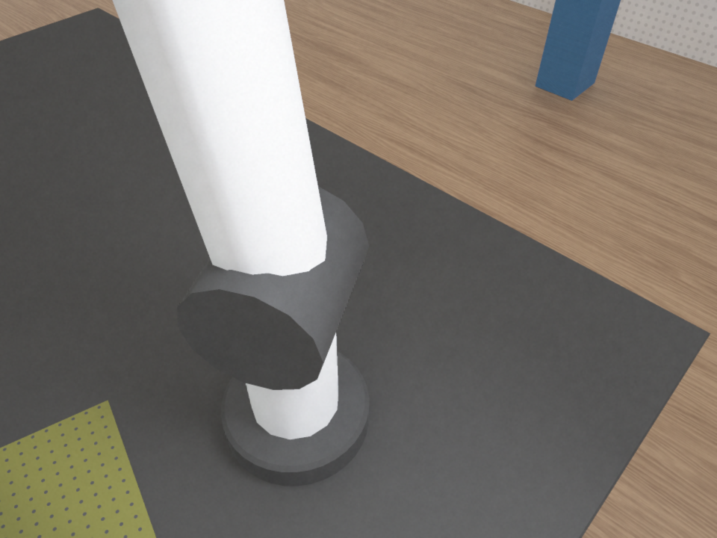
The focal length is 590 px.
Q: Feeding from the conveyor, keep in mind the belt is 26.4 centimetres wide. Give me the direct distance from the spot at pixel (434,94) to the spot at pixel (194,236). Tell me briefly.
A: Somewhere around 204.3 centimetres.
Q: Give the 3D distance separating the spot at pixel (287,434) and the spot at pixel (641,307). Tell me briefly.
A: It's about 42.3 centimetres.
